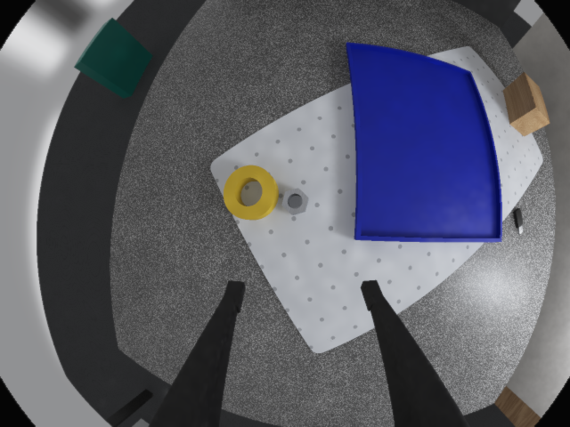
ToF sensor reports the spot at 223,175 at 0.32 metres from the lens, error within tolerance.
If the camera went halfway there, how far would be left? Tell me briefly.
It works out to 0.16 metres.
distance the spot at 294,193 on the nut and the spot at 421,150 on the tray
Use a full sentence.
A string stretched from the spot at 294,193 on the nut to the spot at 421,150 on the tray would measure 0.22 metres.
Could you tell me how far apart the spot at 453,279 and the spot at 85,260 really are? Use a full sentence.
A string stretched from the spot at 453,279 to the spot at 85,260 would measure 2.901 metres.
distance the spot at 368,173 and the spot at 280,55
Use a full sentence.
The direct distance between the spot at 368,173 and the spot at 280,55 works out to 0.294 metres.
